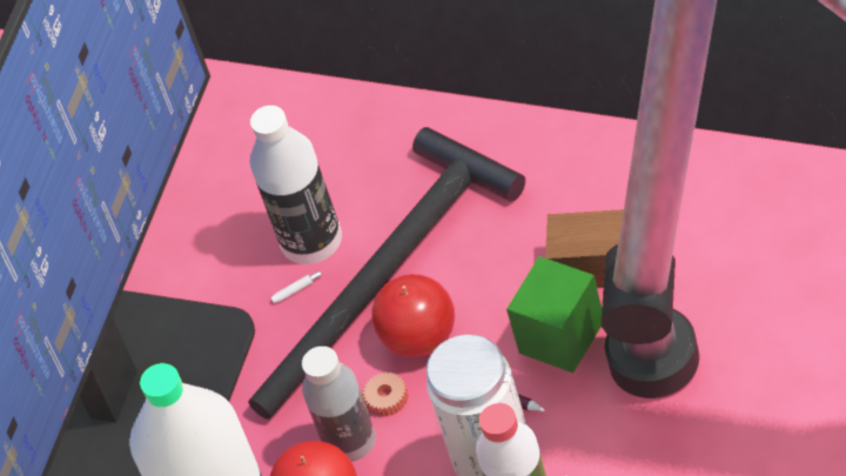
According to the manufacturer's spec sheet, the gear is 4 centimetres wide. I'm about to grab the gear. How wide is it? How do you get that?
True span: about 4.0 cm (from the question)
No estimate is needed, so the answer is 4.0 cm.
